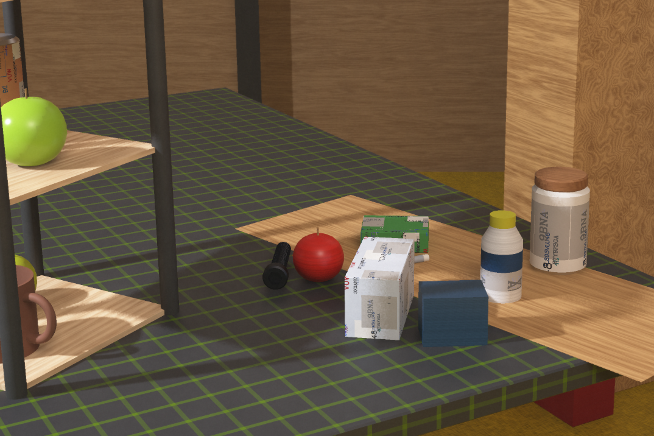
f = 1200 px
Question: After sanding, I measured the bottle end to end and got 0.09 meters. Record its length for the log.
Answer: 0.09 meters

